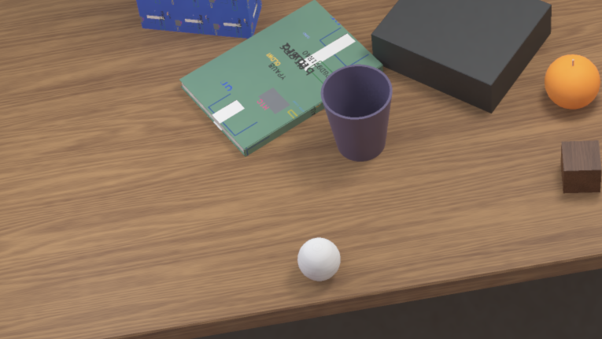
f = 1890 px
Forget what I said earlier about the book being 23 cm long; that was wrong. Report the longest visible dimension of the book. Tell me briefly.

Roughly 22 cm.

